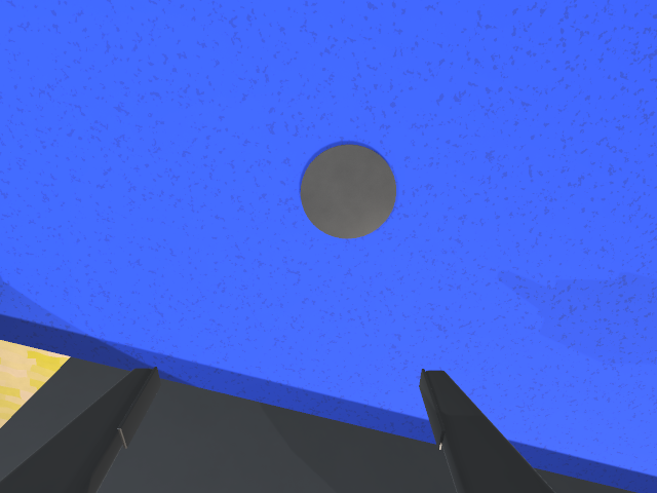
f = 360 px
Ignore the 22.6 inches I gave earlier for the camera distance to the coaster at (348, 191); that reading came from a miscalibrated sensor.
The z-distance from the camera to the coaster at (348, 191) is 13.4 inches.
